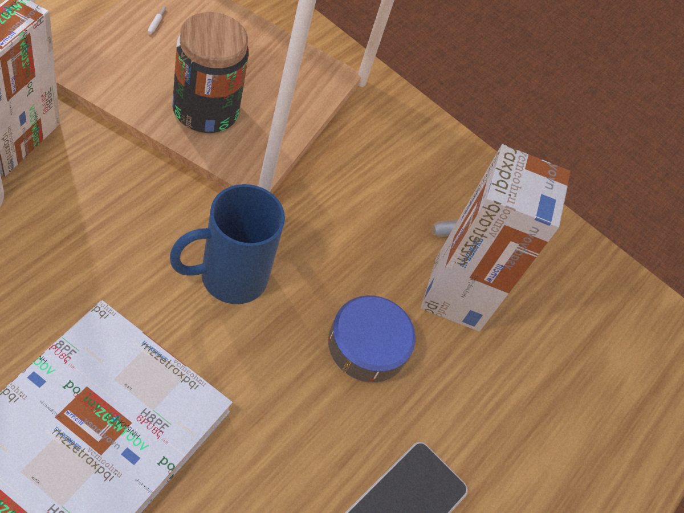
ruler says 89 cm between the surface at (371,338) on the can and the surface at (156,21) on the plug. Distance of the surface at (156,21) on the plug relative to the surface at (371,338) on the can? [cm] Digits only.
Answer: 89
